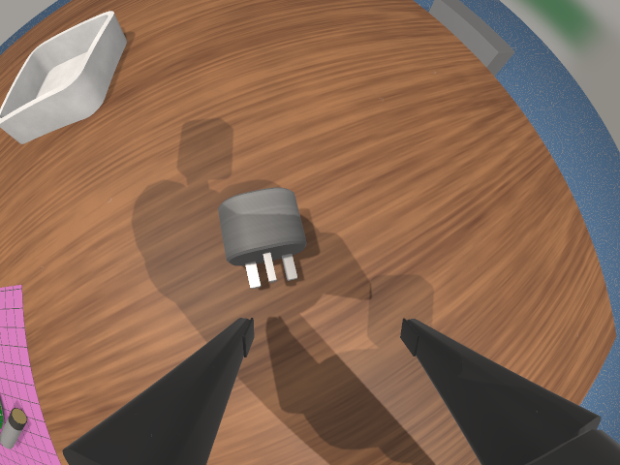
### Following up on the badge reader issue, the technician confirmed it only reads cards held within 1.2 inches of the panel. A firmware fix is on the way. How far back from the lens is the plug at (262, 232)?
Roughly 5.2 inches

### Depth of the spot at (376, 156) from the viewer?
Roughly 7.9 inches

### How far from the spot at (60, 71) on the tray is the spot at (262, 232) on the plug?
Roughly 14.3 inches

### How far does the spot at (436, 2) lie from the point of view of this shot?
Roughly 48.8 inches

